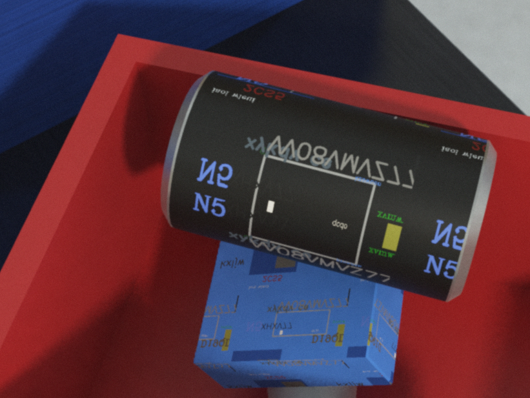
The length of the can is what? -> 12.1 cm.
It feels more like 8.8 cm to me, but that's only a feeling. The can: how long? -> 12.1 cm.
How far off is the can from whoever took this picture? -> 41.8 cm.
